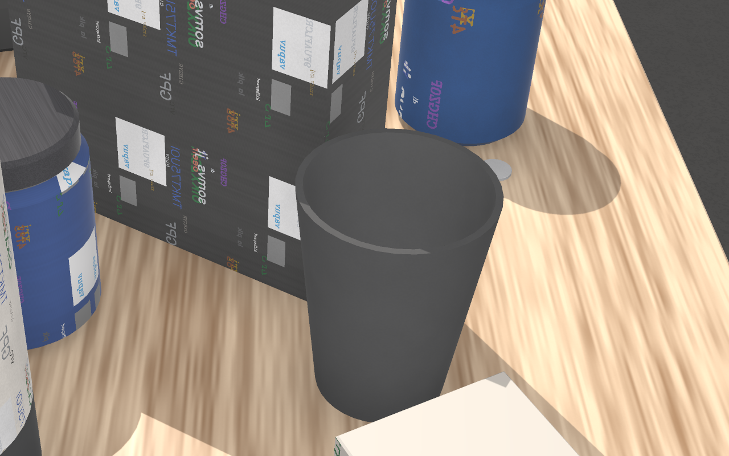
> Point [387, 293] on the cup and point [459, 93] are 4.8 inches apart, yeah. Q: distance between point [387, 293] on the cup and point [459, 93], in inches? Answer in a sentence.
That's given as 4.8 inches.
